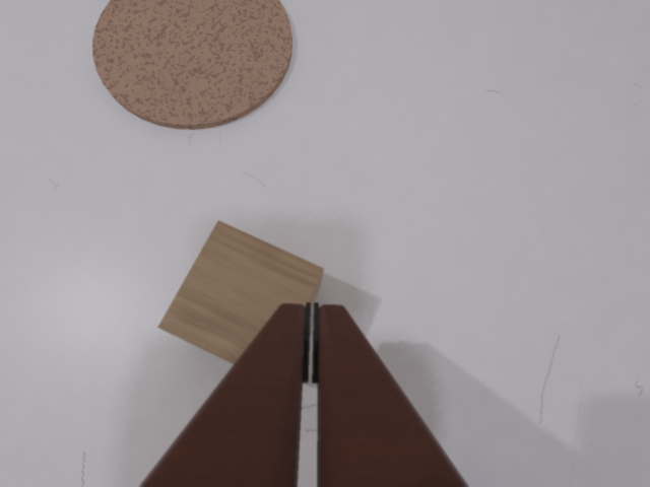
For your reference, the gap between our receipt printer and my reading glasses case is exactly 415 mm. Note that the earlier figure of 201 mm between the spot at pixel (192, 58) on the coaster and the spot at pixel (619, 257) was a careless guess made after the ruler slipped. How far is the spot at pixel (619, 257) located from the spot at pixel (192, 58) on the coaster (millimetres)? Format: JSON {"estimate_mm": 215}
